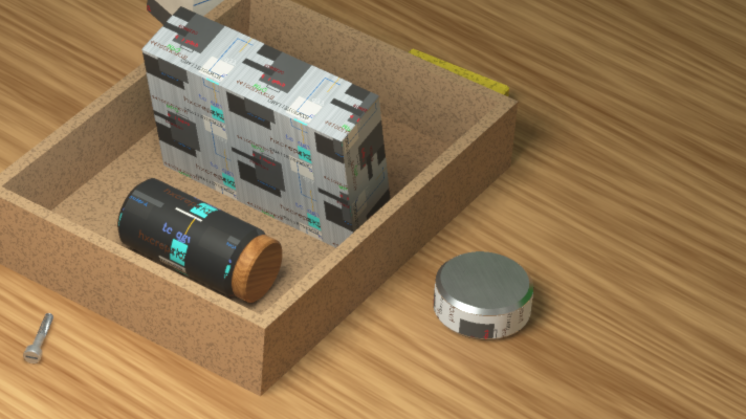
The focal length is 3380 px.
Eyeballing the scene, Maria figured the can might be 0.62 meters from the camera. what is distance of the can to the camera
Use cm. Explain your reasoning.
True span ≈ 8.3 cm
Edge pixels: (435, 290), (531, 300)
Span in the image = √((531 - 435)² + (300 - 290)²) = 97 px
Depth = focal length × true span / span in the image = 3380 × 8.3 / 97 = 289.2 cm
